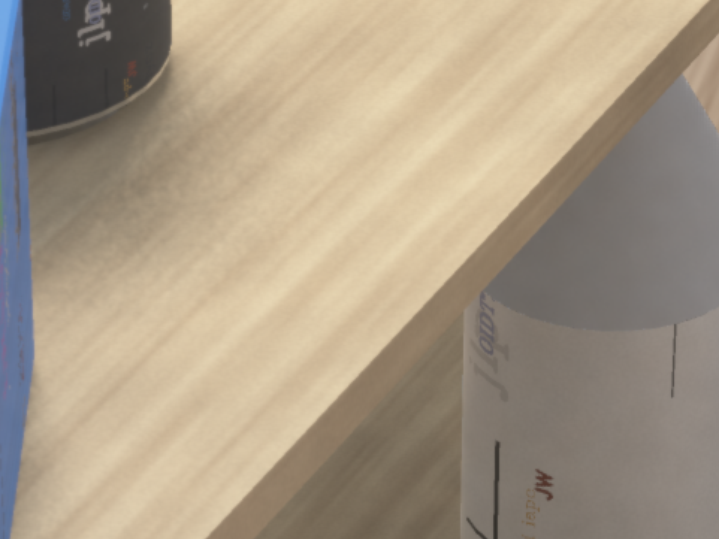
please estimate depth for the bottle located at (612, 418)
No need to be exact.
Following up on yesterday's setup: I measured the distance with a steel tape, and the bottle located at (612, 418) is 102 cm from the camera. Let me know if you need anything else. 102 cm
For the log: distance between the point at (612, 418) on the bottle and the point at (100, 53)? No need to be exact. 25 cm
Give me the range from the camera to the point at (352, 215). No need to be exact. 79 cm
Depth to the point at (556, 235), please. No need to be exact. 100 cm
